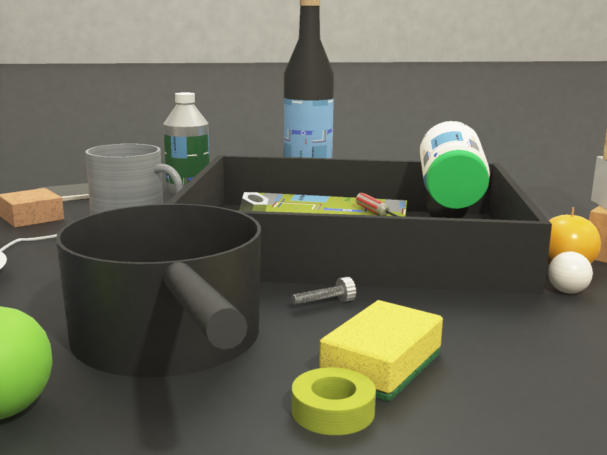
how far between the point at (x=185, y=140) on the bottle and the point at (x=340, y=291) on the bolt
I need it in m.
About 0.485 metres.
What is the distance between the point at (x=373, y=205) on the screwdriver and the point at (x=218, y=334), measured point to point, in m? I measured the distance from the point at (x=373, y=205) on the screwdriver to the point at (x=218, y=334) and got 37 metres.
I think there's been a mix-up: it looks like 0.549 metres, not 37 metres.
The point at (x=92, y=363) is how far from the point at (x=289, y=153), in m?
About 0.578 metres.
